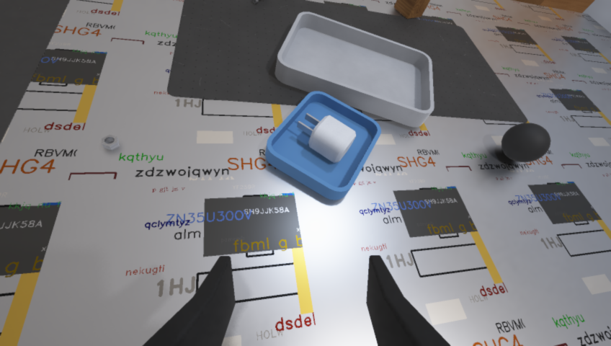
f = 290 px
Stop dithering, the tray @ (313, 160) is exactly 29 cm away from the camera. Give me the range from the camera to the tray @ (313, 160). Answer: 29 cm
